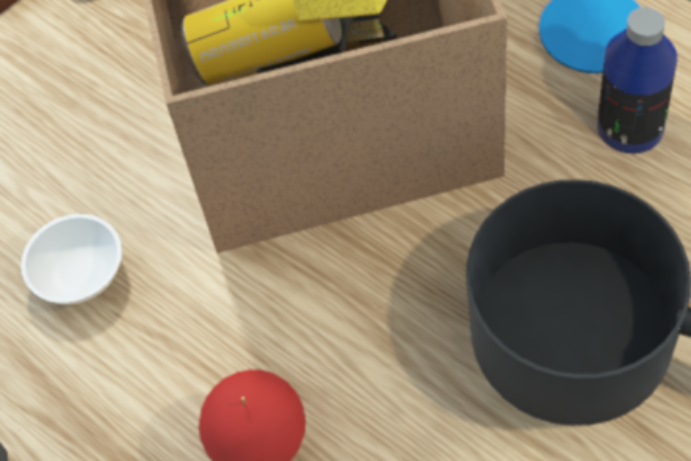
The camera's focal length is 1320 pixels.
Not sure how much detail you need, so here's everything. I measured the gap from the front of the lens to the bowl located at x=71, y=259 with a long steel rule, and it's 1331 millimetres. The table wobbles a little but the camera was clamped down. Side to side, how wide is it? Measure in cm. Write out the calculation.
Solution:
Depth = 133.1 cm (as stated)
Endpoints: (22, 259), (119, 259)
Size in the image = 119 - 22 = 97 px
Physical size = depth · size in the image / focal length = 133.1 · 97 / 1320 = 9.8 cm
